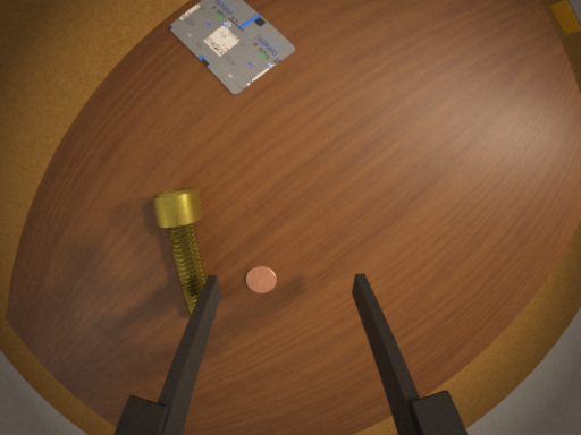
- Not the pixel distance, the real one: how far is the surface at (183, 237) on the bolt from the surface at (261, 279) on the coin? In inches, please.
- Close to 2.6 in.
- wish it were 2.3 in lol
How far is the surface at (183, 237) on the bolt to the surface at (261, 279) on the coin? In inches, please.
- Estimated: 2.6 in.
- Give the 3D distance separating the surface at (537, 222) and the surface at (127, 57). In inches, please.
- It comes to 18.3 in.
